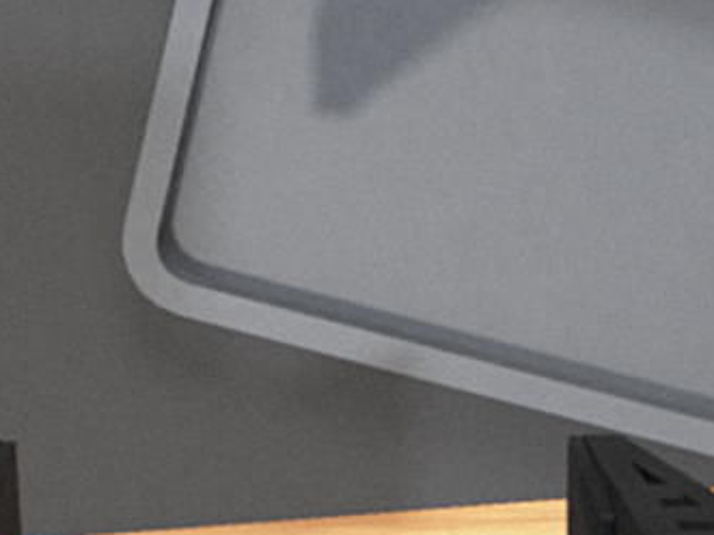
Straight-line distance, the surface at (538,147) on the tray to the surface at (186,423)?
~9 centimetres
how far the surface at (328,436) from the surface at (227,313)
~3.5 centimetres
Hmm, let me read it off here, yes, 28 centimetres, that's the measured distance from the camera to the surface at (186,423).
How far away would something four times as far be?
112 centimetres
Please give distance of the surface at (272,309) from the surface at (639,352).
~7.2 centimetres
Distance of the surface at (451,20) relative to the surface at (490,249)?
~4.5 centimetres
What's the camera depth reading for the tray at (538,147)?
~26.1 centimetres
